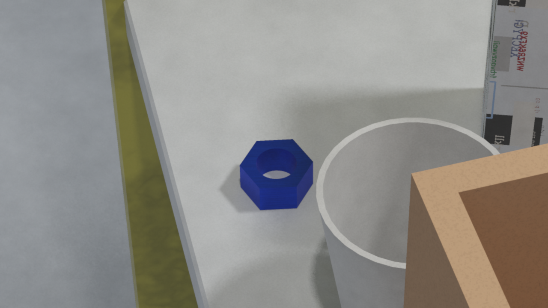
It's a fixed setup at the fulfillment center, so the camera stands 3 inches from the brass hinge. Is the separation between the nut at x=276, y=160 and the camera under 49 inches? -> Yes.
